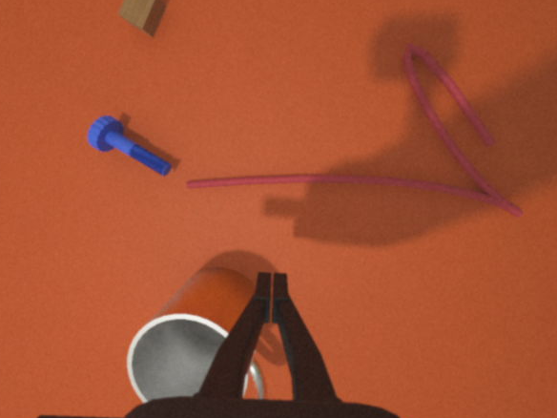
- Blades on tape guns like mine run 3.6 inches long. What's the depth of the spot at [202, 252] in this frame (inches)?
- Around 9.7 inches.
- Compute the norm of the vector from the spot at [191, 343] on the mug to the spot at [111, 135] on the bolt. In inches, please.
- Around 7.4 inches.
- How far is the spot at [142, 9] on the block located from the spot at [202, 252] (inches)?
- Around 7.7 inches.
